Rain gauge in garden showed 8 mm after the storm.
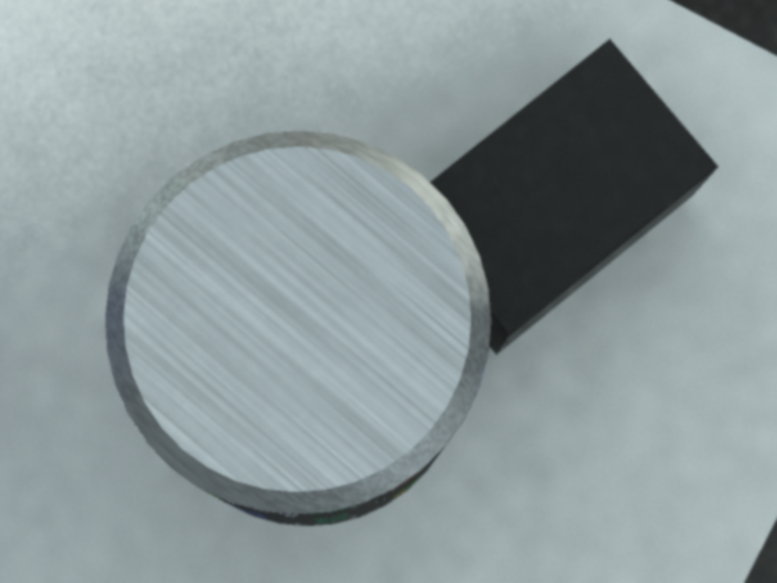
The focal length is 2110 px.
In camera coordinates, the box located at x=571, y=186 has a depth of 475 mm.
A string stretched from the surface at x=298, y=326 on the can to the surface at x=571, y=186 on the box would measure 100 mm.
